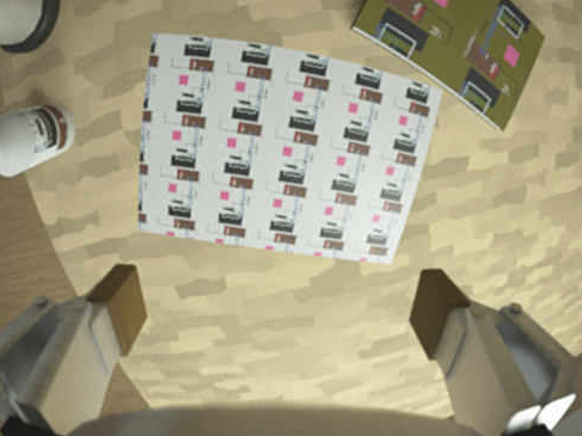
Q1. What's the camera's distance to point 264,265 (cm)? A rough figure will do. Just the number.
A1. 37

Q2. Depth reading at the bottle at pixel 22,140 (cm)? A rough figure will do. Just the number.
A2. 20

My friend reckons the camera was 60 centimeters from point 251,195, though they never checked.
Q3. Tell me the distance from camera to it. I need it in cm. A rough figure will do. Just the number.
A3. 33

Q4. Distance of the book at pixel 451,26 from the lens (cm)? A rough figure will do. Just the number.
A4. 26

